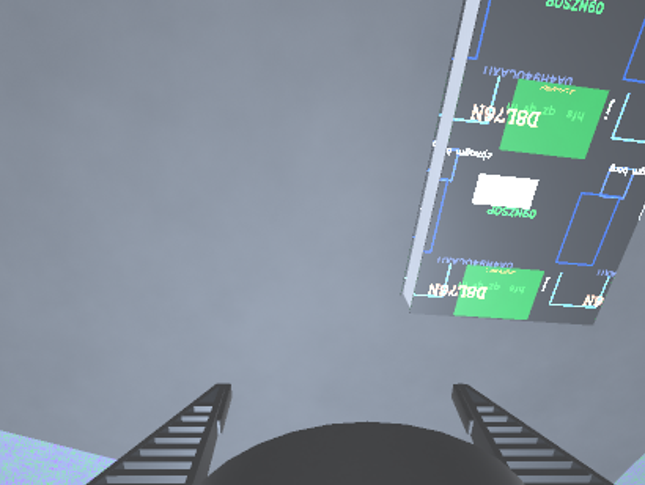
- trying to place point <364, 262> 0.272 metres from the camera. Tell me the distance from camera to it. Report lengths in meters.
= 0.323
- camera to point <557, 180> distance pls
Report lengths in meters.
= 0.279
